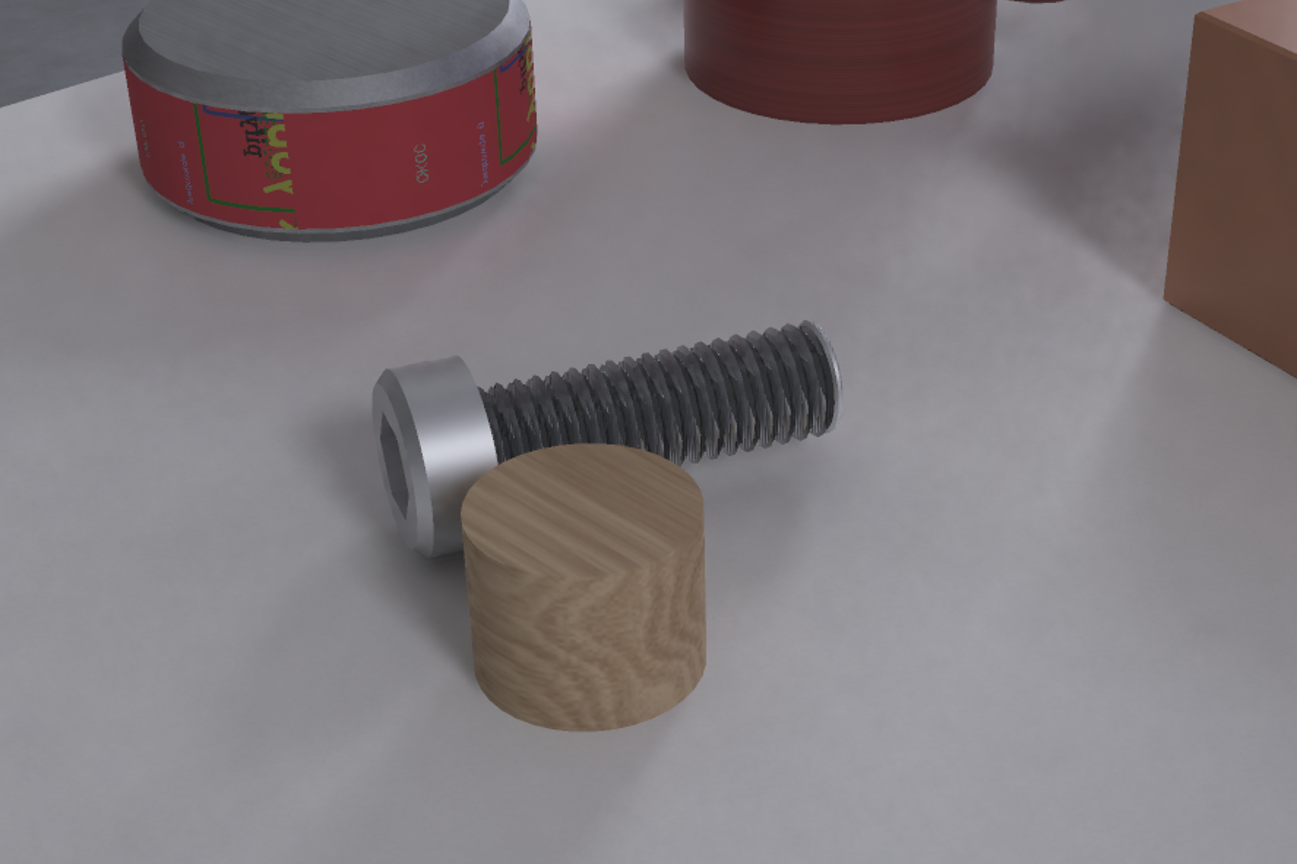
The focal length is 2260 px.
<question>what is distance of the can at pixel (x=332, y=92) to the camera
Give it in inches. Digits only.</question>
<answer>17.4</answer>
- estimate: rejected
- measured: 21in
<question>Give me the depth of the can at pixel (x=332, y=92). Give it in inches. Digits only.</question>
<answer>21</answer>
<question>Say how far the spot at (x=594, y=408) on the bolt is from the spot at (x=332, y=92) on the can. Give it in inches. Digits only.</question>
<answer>5.6</answer>
